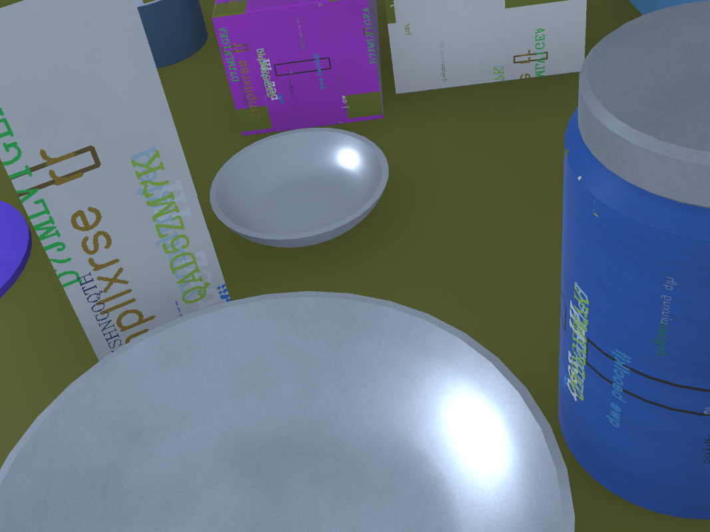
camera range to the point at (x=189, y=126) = 19 in
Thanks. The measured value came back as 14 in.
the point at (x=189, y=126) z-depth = 14 in
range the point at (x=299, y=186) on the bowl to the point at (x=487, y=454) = 5 in
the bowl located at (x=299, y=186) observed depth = 12 in
